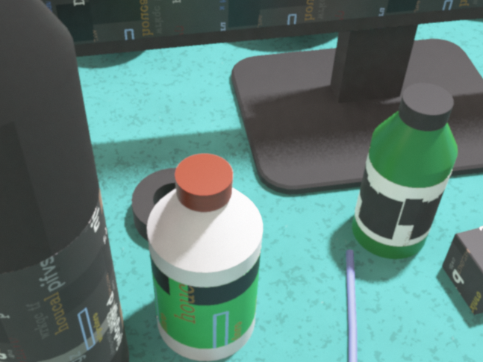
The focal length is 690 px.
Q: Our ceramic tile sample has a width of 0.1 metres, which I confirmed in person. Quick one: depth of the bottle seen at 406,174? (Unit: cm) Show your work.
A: Actual size ≈ 5.2 cm
Endpoints: (367, 156), (446, 184)
Size in the image = sqrt((446 - 367)^2 + (184 - 156)^2) = 84 px
Depth = focal length * actual size / size in the image = 690 * 5.2 / 84 = 42.7 cm
